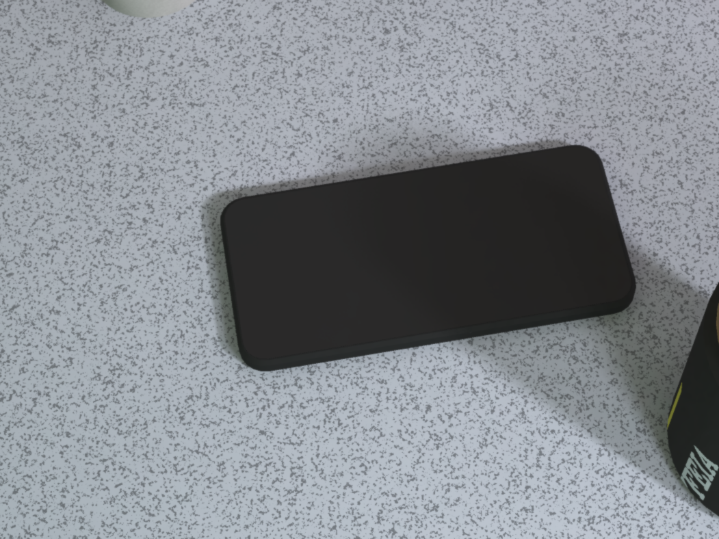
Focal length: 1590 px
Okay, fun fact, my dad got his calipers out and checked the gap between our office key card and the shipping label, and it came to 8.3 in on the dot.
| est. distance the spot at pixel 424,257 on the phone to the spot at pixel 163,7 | 6.2 in. |
